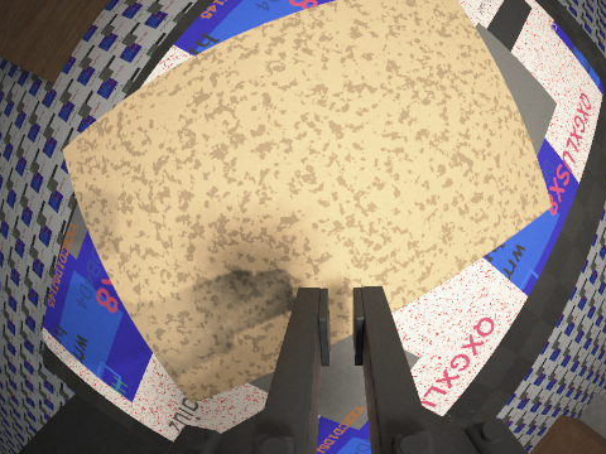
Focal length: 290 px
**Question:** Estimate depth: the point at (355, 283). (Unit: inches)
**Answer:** Roughly 5.4 inches from the viewpoint.

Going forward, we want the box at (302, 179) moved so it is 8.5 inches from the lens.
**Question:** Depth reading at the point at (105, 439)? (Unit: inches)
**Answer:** I'd say 12.4 inches.

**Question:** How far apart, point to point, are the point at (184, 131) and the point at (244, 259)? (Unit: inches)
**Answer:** Roughly 2.7 inches.

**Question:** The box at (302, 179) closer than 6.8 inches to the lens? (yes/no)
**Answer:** yes

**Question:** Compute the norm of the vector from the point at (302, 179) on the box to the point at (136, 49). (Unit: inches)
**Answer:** 51.3 inches or so.

